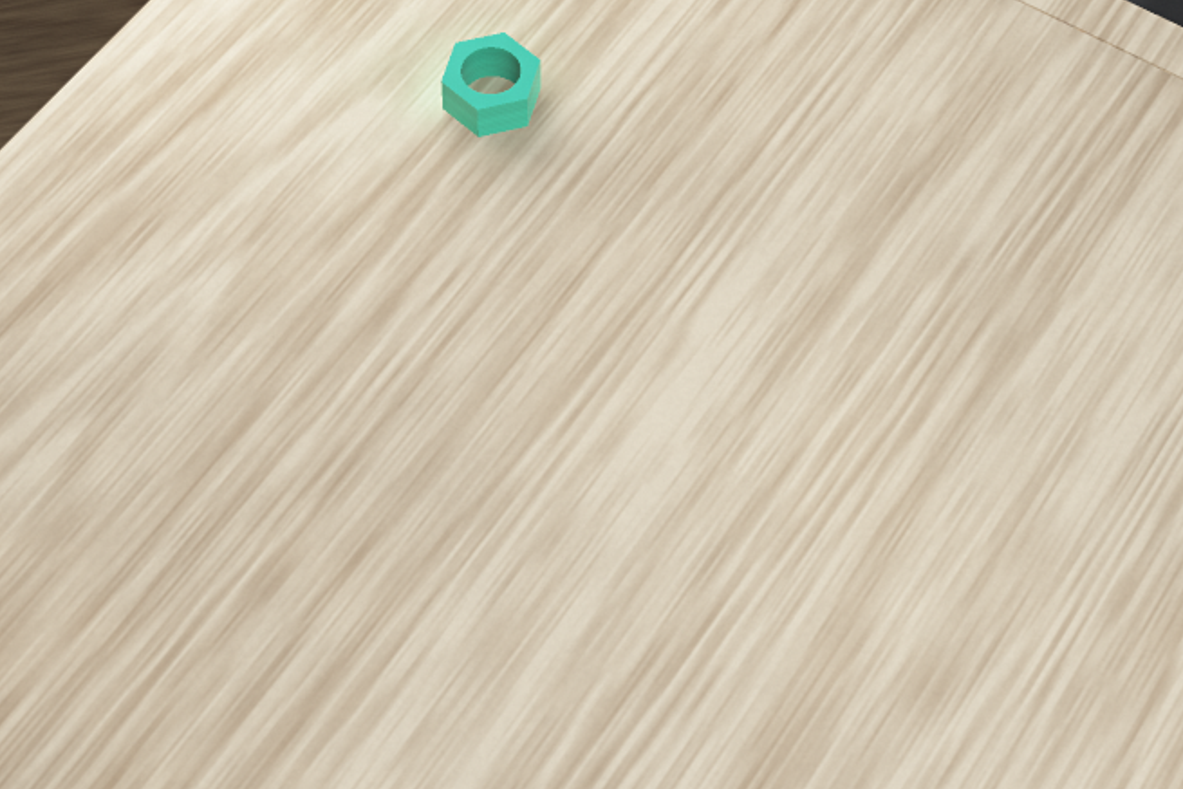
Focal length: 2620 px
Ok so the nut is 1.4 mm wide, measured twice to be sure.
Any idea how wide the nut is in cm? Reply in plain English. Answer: 1.4 mm can't be right. It looks like about 1.4 centimetres.
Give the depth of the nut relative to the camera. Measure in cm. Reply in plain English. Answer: 38.4 centimetres.
